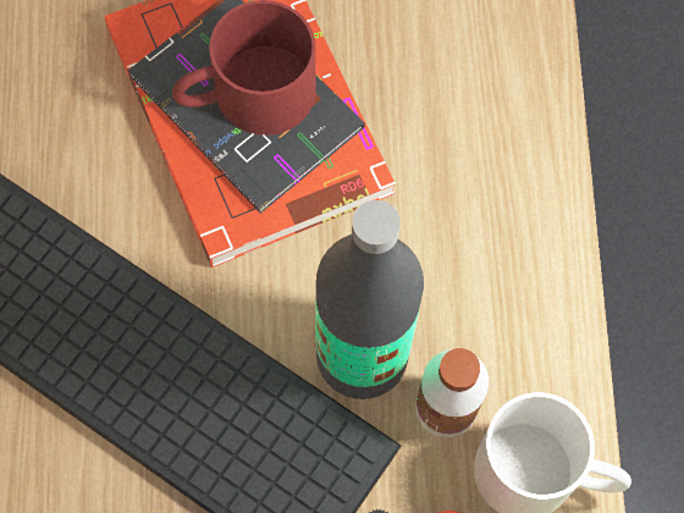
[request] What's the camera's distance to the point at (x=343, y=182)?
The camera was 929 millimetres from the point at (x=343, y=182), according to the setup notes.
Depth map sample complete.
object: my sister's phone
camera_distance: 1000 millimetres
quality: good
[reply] 929 millimetres.
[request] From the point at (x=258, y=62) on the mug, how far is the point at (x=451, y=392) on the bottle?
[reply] 270 millimetres.
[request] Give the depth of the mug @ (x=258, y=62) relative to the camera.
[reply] 945 millimetres.
